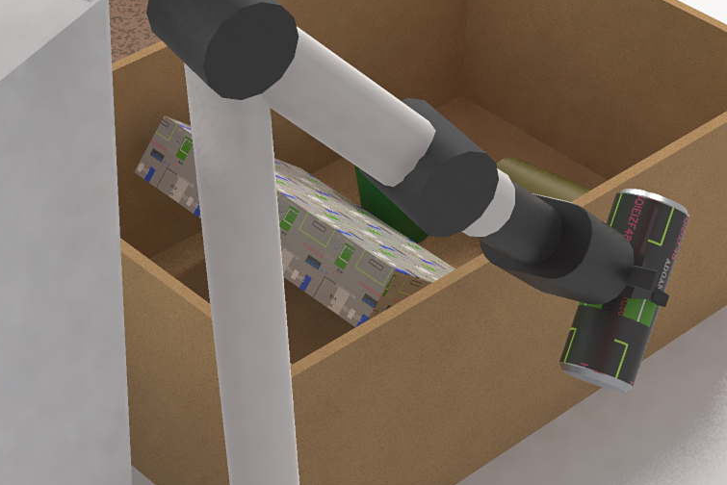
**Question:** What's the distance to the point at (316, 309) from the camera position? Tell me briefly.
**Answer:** It's roughly 6.1 feet from the lens.

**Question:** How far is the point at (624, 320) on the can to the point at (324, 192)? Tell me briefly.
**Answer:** Somewhere around 1.6 feet.

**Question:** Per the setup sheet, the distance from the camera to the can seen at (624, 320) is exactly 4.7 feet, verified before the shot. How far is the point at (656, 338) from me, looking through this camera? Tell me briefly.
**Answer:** The camera is 6 feet from the point at (656, 338).

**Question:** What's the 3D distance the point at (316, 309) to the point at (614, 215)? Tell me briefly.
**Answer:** I get 1.5 feet.

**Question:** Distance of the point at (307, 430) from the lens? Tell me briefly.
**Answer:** 4.9 feet.

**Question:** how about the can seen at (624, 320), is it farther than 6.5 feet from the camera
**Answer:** no

